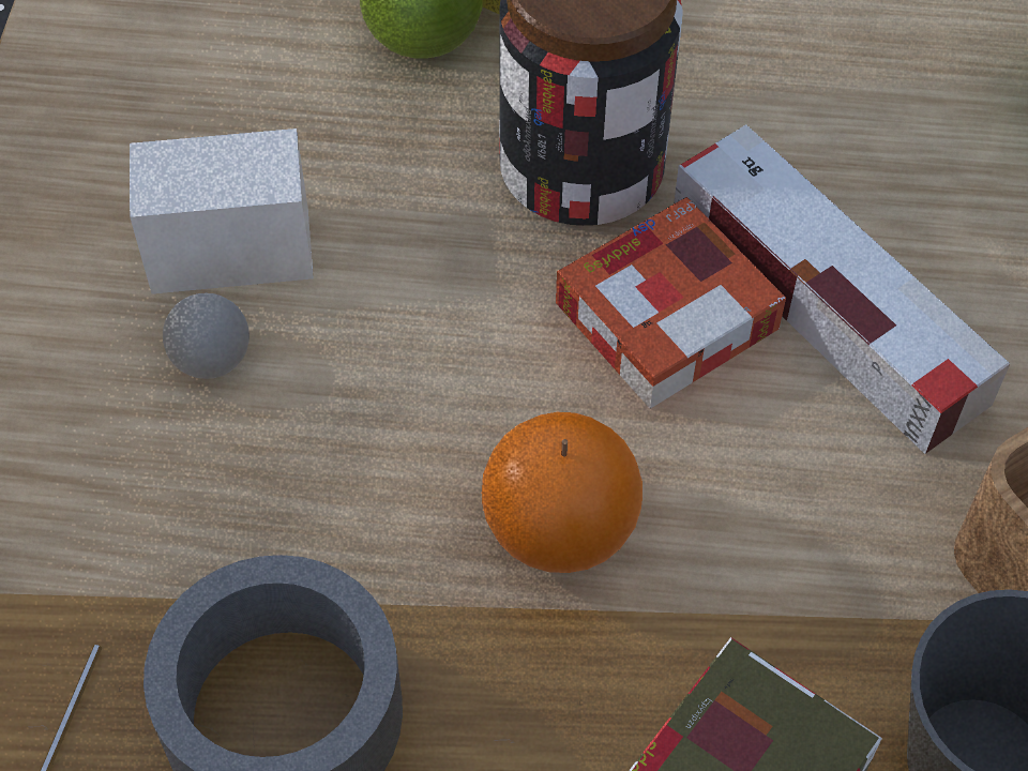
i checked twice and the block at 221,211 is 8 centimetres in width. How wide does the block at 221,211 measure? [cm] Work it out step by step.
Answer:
Physical size ≈ 8.0 cm (from the question)
So the width is 8.0 cm.
